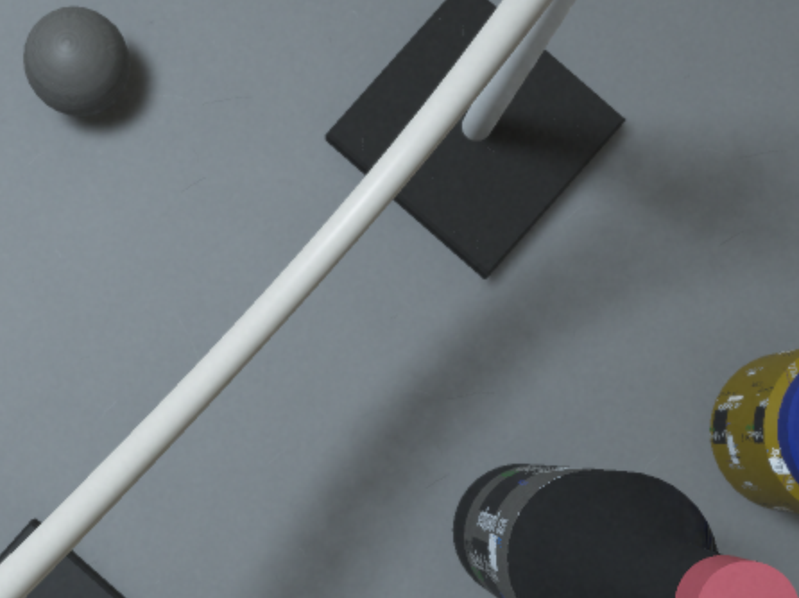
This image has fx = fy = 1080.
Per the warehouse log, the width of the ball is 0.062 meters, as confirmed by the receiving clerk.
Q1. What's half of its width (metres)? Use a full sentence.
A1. That would be 0.031 meters.

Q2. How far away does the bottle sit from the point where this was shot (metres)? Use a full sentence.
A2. Measured from the camera, the bottle is 0.424 meters away.

